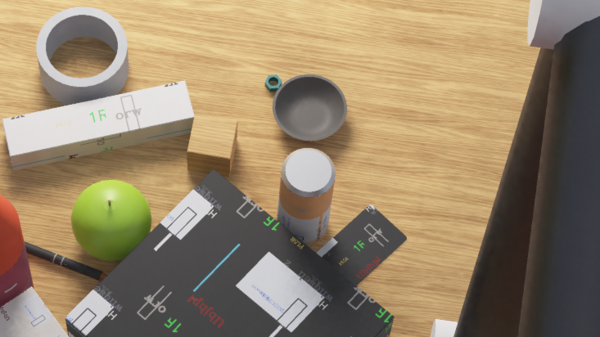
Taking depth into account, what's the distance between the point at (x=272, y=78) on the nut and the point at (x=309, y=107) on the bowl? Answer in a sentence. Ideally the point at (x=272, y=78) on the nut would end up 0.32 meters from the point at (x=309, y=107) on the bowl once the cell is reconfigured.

The 3D distance between the point at (x=272, y=78) on the nut and the point at (x=309, y=107) on the bowl comes to 0.05 meters.

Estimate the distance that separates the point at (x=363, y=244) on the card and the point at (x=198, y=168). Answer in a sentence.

The segment joining the point at (x=363, y=244) on the card and the point at (x=198, y=168) has a length of 0.19 meters.

